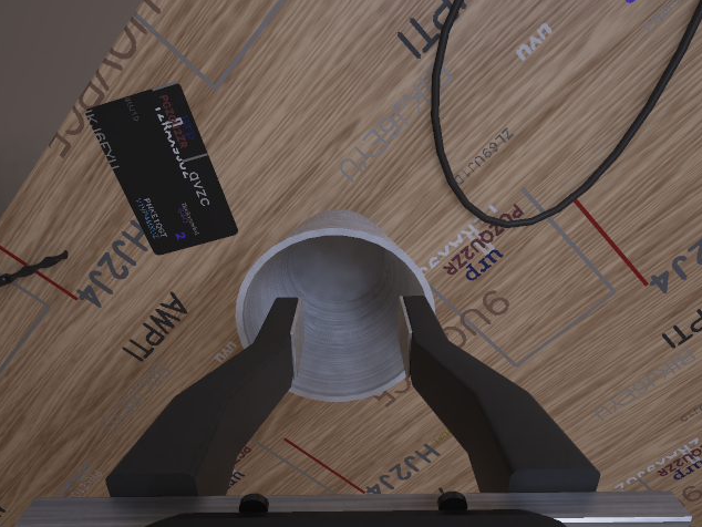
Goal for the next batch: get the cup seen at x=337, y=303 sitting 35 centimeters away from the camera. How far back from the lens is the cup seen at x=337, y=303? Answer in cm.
25.5 cm
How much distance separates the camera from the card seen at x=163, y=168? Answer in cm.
22.7 cm
